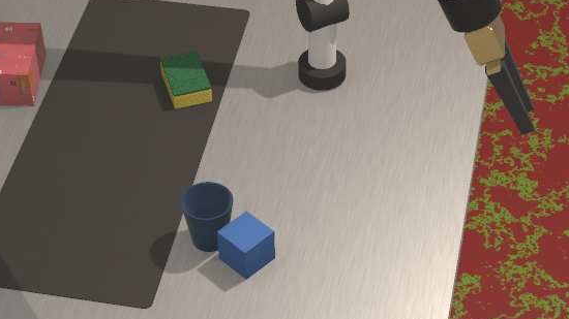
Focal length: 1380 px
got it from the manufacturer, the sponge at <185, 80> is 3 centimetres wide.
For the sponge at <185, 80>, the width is 3 centimetres.
